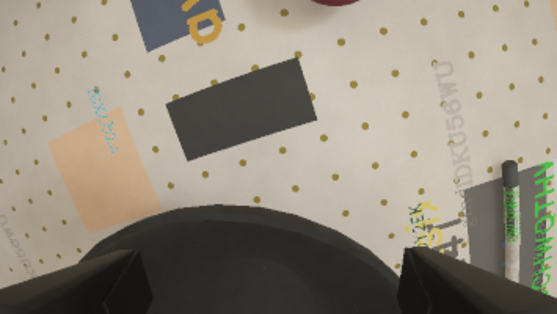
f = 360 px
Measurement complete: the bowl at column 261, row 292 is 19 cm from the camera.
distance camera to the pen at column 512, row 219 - 16.4 cm
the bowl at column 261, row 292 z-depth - 19 cm
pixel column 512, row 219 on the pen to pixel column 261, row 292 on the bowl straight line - 14.8 cm
